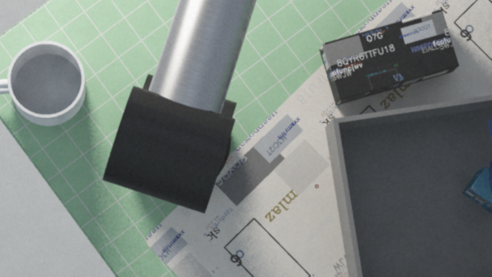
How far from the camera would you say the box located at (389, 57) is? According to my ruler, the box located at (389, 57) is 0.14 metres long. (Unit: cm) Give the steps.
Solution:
Actual span = 14.0 cm, as given
Opposite edges: (327, 75), (451, 39)
Span in pixels = sqrt((451 - 327)^2 + (75 - 39)^2) = 129 px
Focal length ≈ 2940 px
Distance from the camera = focal length * actual span / span in pixels = 2940 * 14.0 / 129 = 319.1 cm
